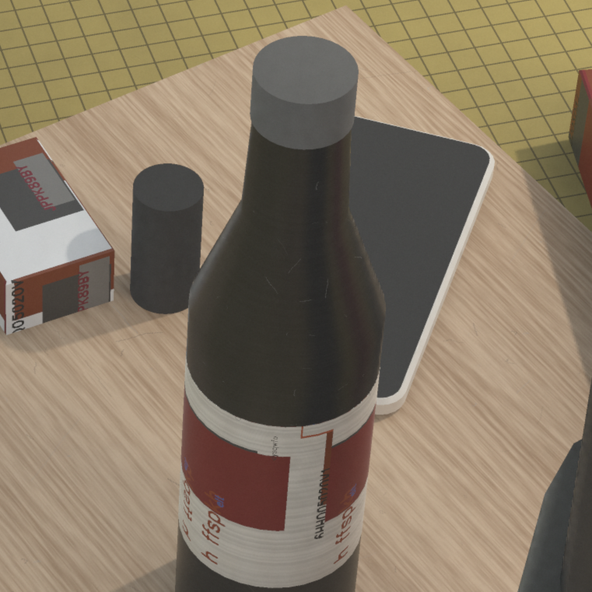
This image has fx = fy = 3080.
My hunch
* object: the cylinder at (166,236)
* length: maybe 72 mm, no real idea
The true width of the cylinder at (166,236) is 25 mm.
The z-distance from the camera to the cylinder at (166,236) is 1102 mm.
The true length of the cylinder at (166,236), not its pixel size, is 57 mm.
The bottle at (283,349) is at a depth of 912 mm.
